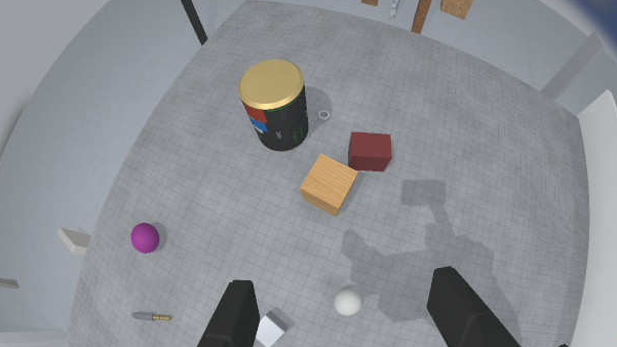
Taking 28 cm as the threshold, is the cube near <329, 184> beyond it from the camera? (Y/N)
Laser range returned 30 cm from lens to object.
Y
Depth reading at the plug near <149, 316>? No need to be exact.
around 28 cm
